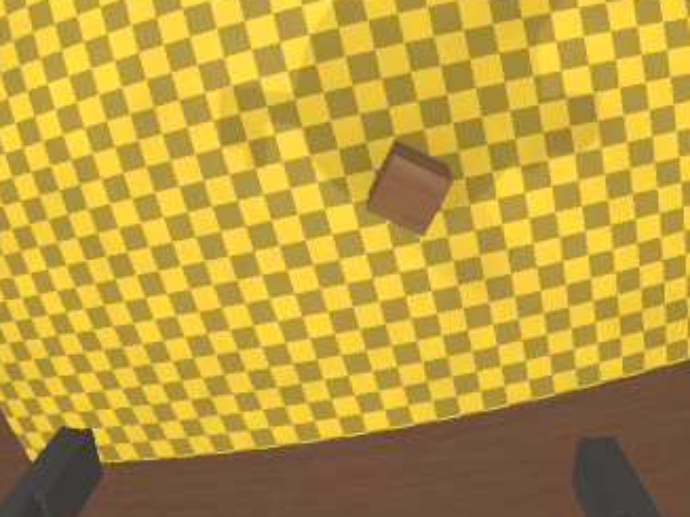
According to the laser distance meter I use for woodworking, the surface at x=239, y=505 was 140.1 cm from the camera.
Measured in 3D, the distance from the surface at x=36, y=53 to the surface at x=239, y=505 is 134.2 cm.
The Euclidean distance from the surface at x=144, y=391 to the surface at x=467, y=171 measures 19.4 cm.
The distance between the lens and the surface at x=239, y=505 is 140.1 cm.
